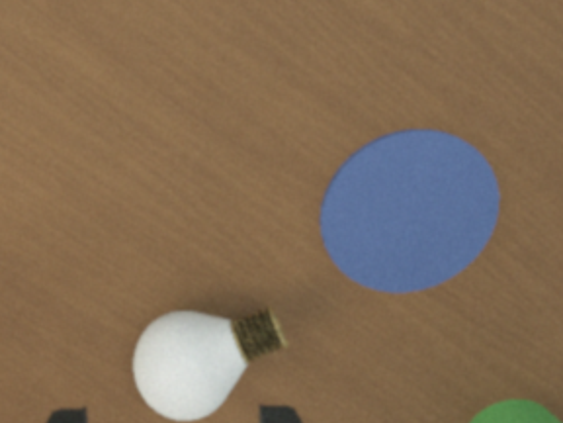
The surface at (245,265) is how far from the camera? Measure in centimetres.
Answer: ~34.3 cm
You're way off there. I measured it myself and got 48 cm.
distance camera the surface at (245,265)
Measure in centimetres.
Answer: 48 cm
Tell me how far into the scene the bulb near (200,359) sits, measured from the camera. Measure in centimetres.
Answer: ~42.5 cm
